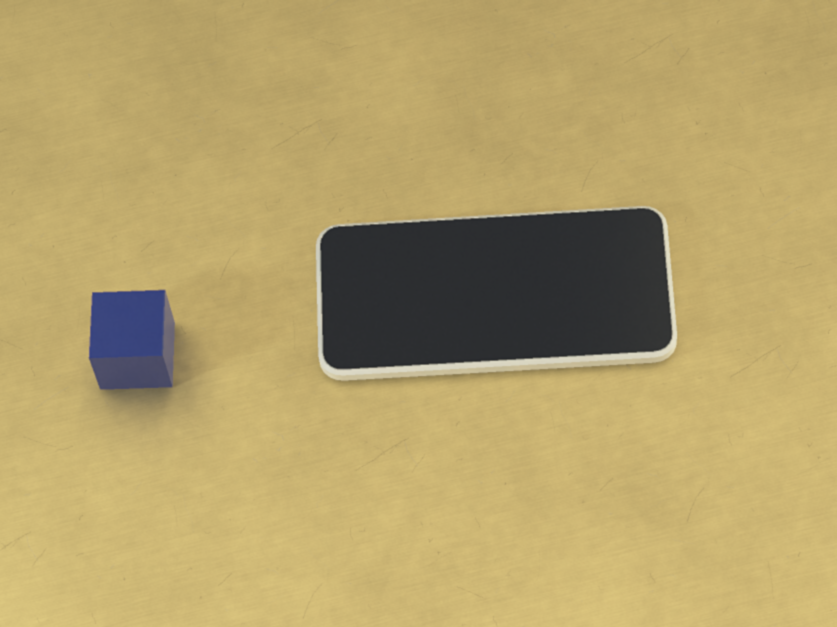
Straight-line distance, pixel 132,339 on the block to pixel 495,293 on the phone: 15.9 cm.
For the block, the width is 3.6 cm.
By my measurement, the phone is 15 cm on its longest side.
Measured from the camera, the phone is 118 cm away.
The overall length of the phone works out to 15 cm.
